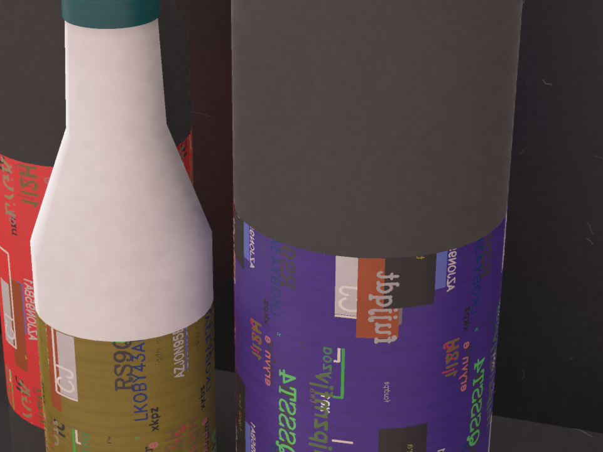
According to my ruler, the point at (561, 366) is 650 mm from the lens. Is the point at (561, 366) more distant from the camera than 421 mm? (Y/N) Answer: Y
